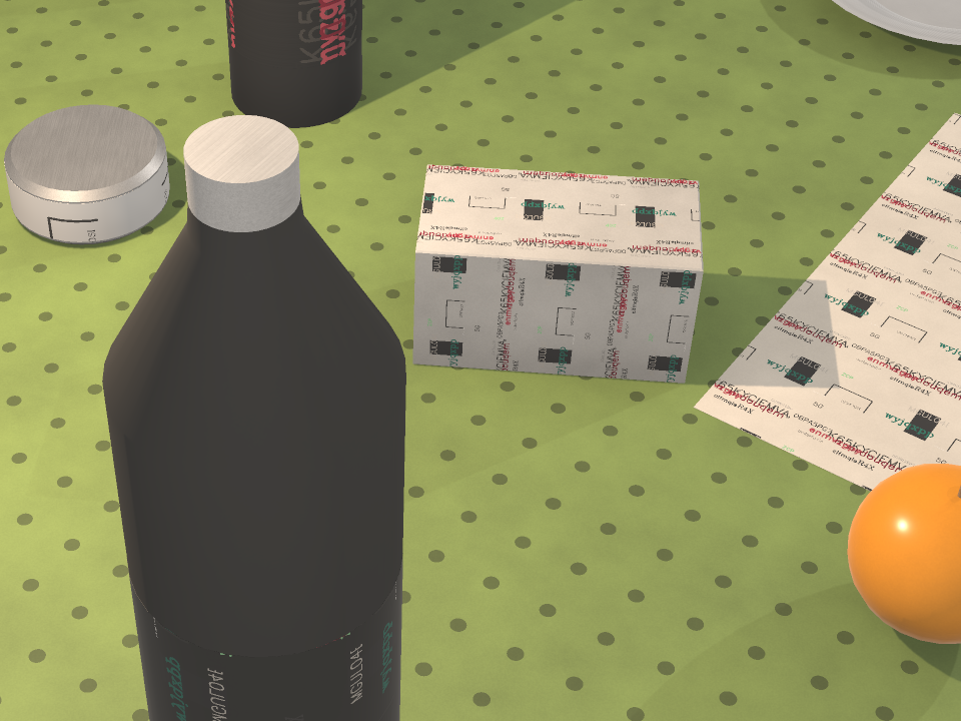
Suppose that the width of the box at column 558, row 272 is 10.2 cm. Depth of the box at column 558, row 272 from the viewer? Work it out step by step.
Actual span = 10.2 cm (from the question)
Edges: (415, 265), (701, 282)
Span in the image = sqrt((701 - 415)^2 + (282 - 265)^2) = 287 px
Focal length ≈ 1770 px
Depth = focal length * actual span / span in the image = 1770 * 10.2 / 287 = 62.9 cm
